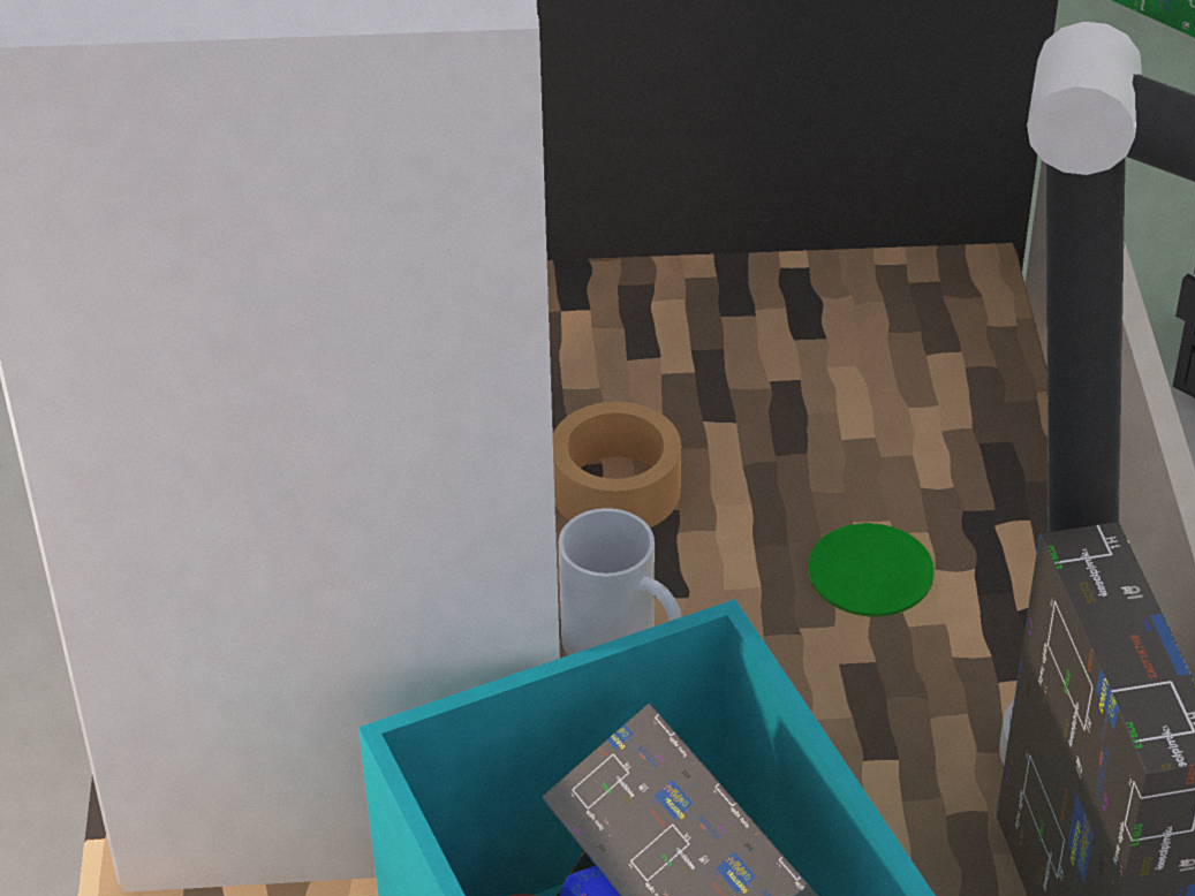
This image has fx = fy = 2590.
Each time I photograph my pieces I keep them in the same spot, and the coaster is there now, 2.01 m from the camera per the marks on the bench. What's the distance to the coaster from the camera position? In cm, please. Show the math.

Distance ~ 201.0 cm, as given
So the depth is 201.0 cm.
